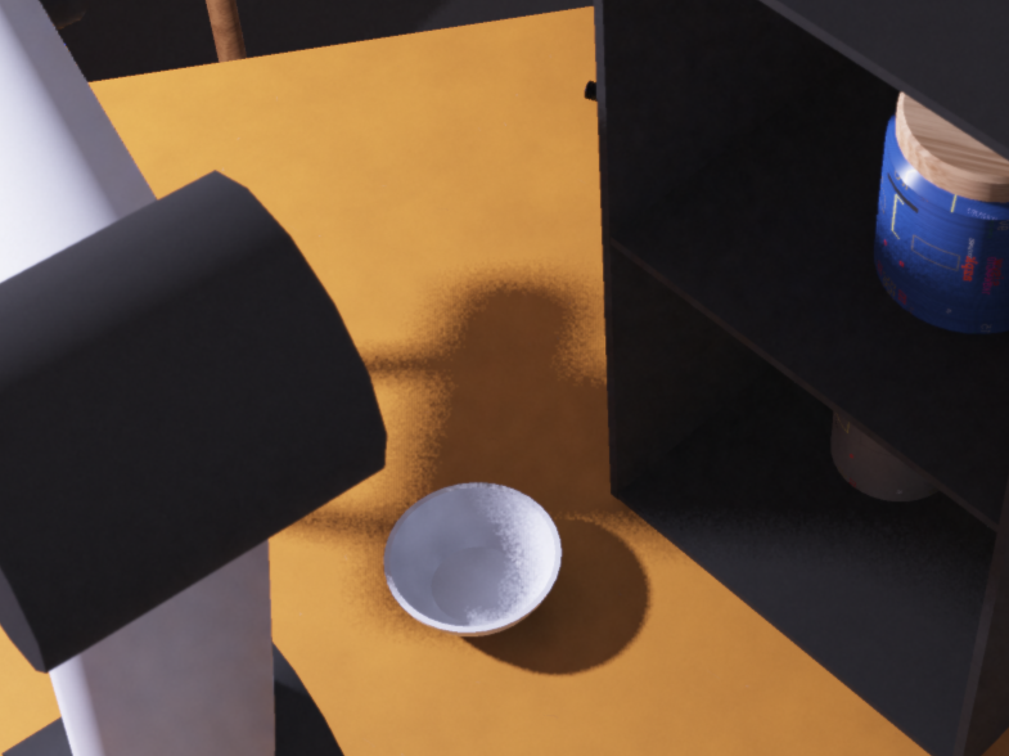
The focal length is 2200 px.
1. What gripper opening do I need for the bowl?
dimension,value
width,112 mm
112 mm
